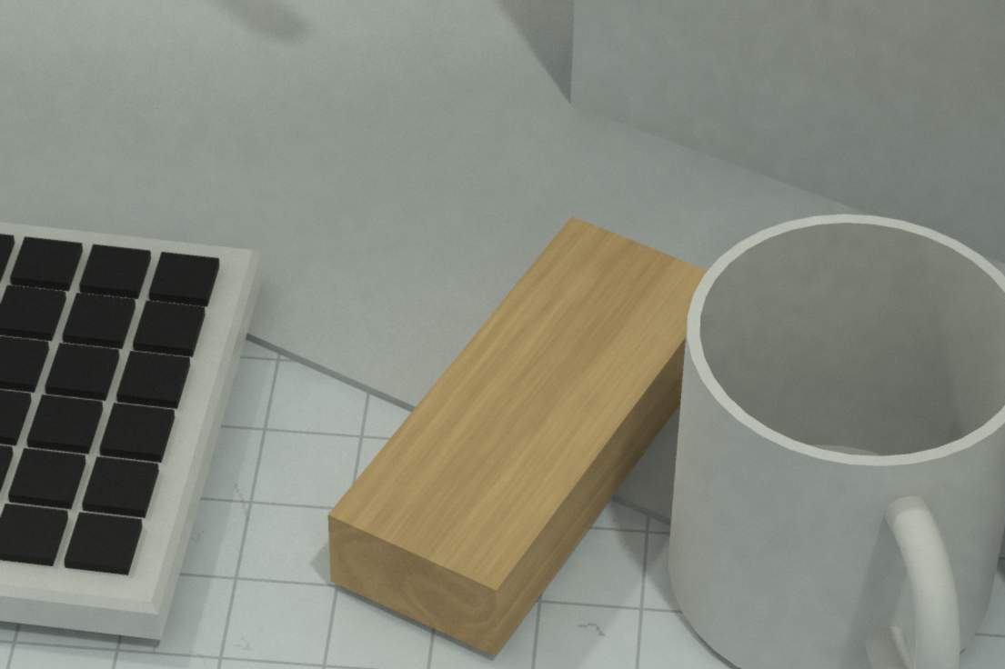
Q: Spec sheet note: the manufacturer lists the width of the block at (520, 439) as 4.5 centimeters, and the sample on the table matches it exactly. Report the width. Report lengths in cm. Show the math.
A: Real size = 4.5 cm (your figure)
No estimate is needed, so the answer is 4.5 cm.
